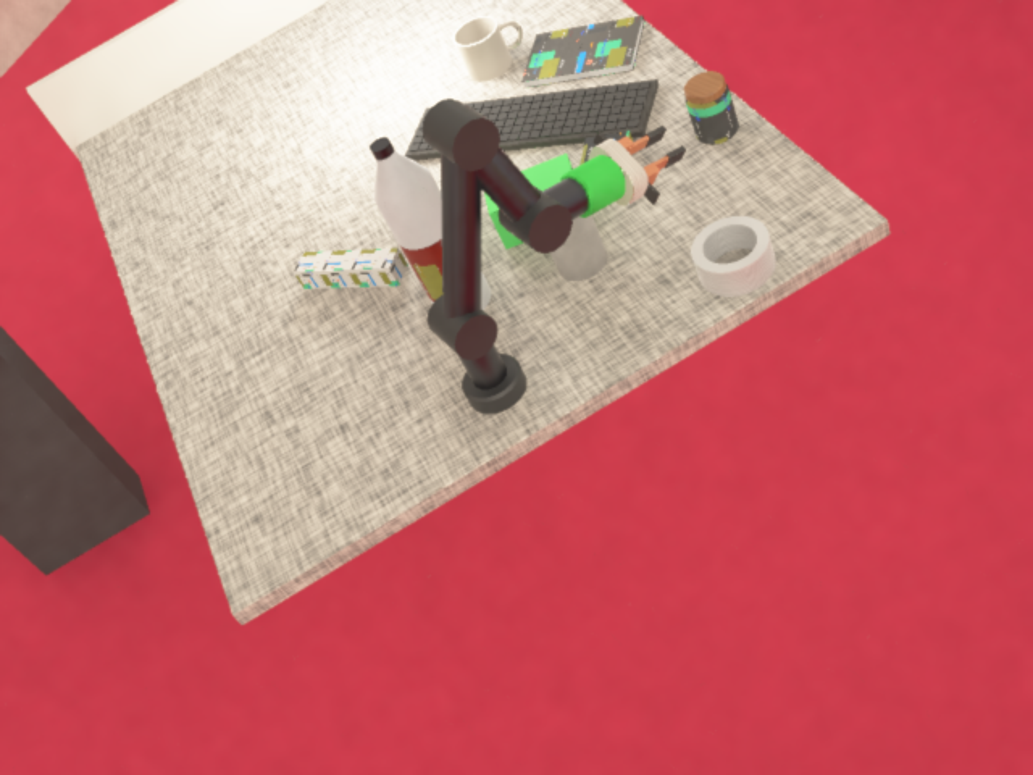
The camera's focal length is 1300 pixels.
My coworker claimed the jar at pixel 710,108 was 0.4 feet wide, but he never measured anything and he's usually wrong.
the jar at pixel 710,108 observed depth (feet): 6.4
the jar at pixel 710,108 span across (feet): 0.2
